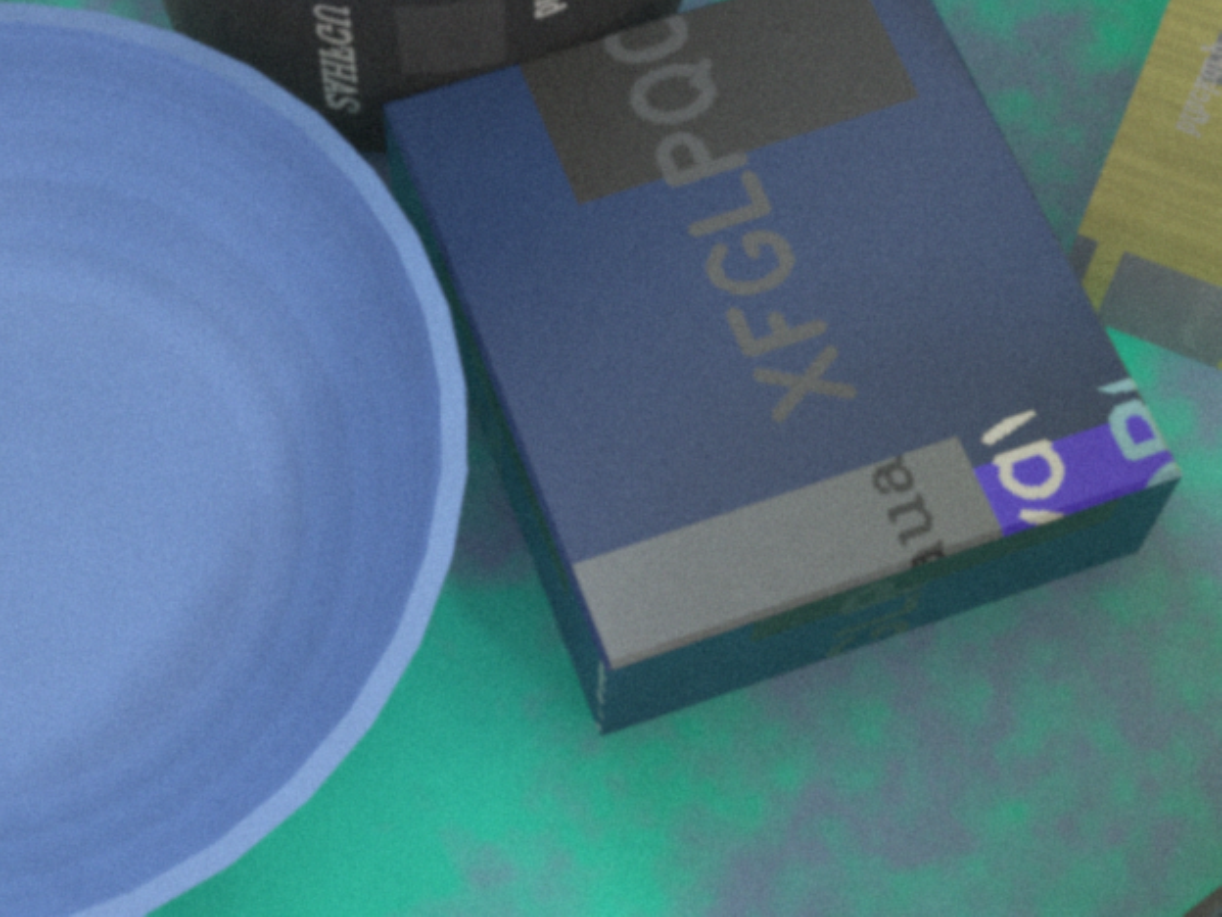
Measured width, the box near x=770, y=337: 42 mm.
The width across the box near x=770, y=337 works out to 42 mm.
